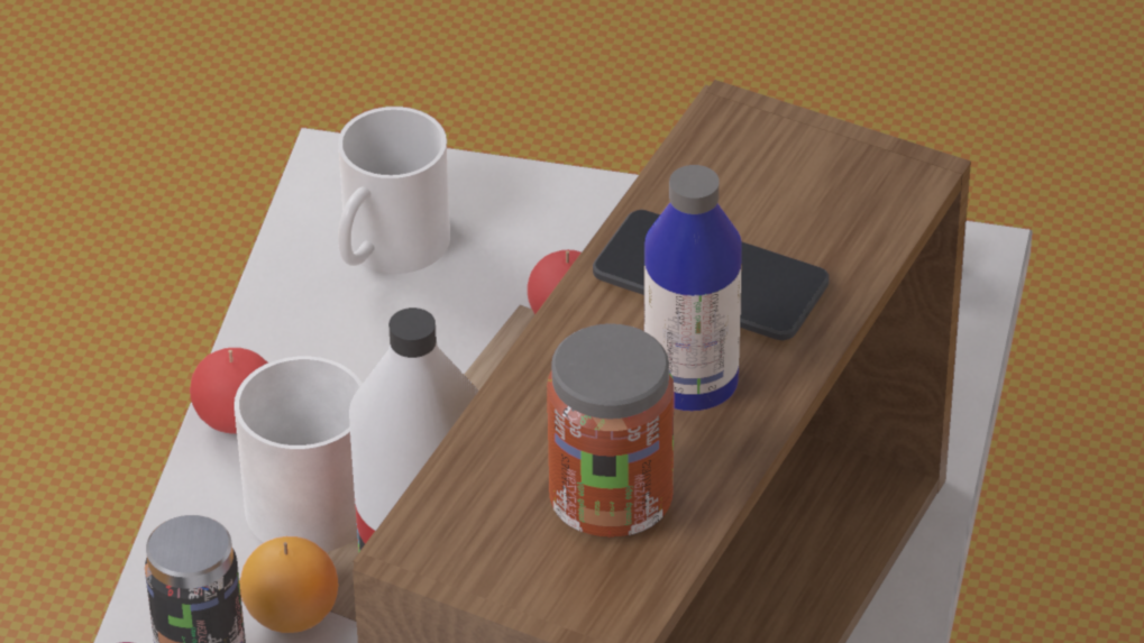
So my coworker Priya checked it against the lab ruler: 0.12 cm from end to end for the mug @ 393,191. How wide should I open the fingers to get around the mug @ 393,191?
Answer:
Looks like 0.08 m.
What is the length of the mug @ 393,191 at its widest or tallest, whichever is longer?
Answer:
I think there's been a mix-up: it looks like 0.12 m, not 0.12 cm.
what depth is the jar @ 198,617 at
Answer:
Maybe 2.71 m.
